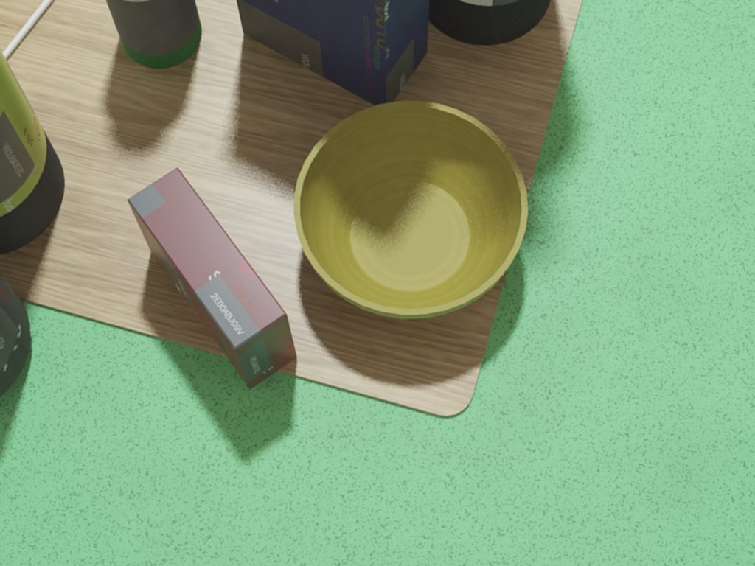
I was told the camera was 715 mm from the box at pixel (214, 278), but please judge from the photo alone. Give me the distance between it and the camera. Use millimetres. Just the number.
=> 618
